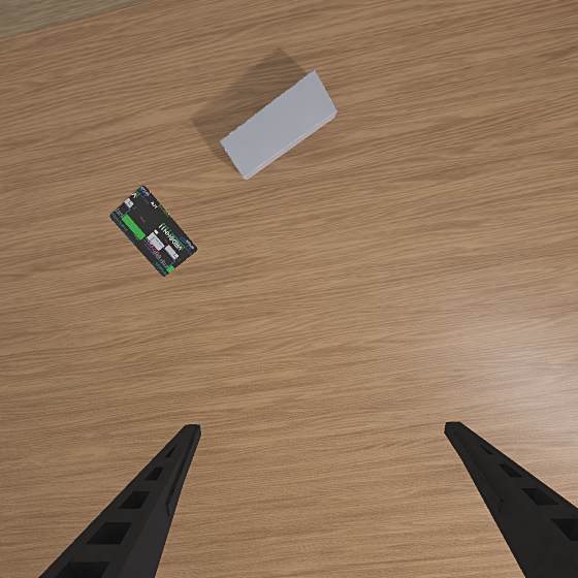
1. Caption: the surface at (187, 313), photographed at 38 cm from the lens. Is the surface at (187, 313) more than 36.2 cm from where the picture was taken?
Yes
